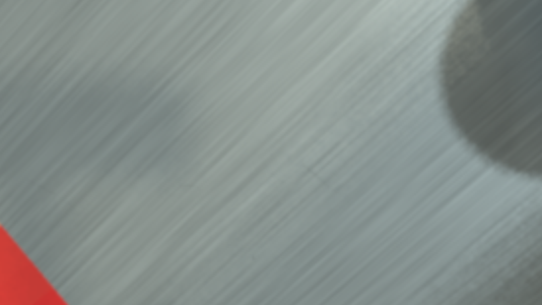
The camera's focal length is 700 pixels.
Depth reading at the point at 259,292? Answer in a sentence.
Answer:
The camera sees the point at 259,292 at a depth of 12.1 inches.
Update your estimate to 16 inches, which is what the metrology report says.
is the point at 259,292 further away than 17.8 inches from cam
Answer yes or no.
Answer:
no
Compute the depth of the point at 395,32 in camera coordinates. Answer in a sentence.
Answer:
In camera coordinates, the point at 395,32 has a depth of 14.4 inches.
